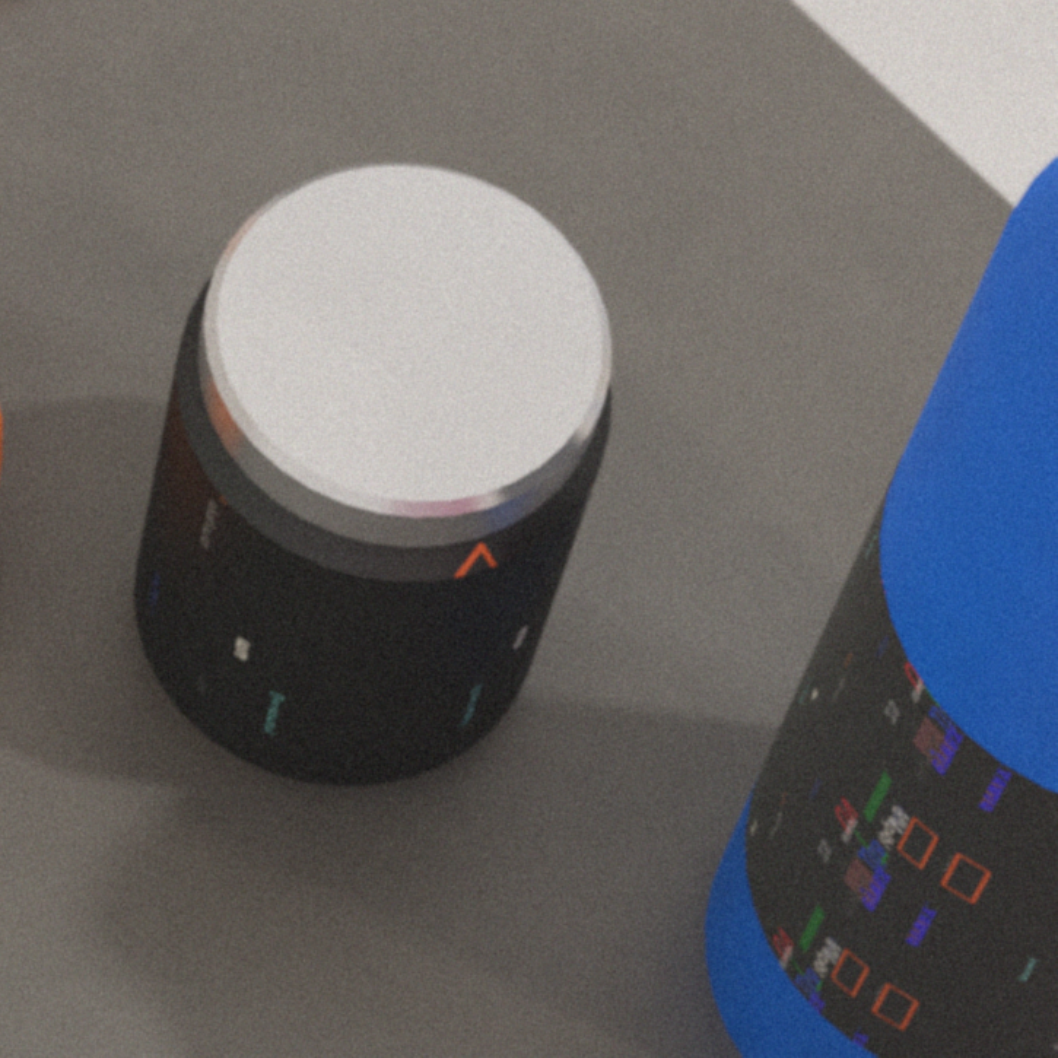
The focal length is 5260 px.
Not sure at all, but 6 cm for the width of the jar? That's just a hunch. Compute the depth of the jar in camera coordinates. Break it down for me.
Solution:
Actual size ≈ 7.6 cm
Opposite edges: (165, 418), (576, 530)
Size in pixels = √((576 - 165)² + (530 - 418)²) = 426 px
Depth = focal length × actual size / size in pixels = 5260 × 7.6 / 426 = 93.8 cm
